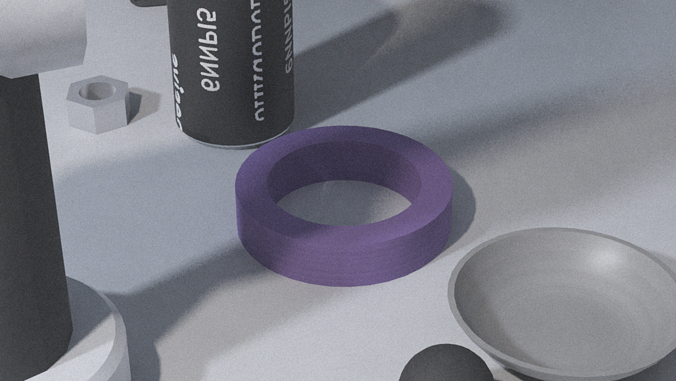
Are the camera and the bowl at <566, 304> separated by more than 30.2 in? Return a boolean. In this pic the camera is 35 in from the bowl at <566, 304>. True
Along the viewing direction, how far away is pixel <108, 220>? 38.5 in
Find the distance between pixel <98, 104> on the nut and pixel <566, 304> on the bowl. 15.6 in
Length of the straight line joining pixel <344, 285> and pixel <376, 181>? 4.9 in
